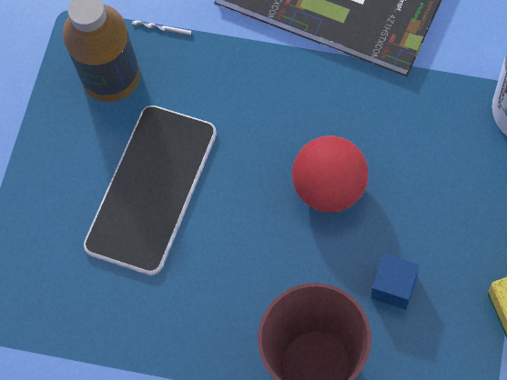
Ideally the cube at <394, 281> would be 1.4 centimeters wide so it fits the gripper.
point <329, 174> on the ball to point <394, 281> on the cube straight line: 10.5 centimeters
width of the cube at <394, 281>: 3.2 centimeters
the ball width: 6.5 centimeters
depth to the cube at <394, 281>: 99.1 centimeters
